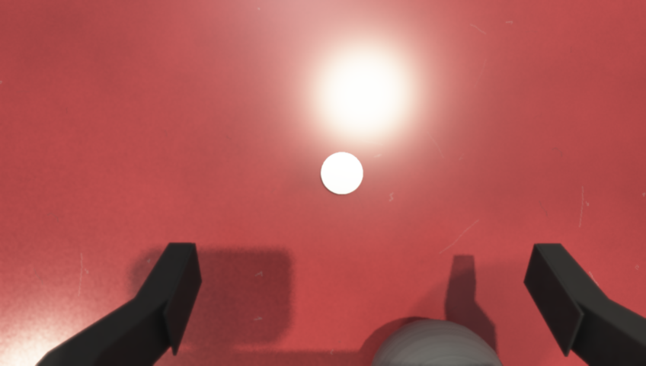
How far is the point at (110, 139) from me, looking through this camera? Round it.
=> ~19 cm
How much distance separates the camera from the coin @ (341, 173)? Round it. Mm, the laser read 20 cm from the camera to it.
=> 20 cm
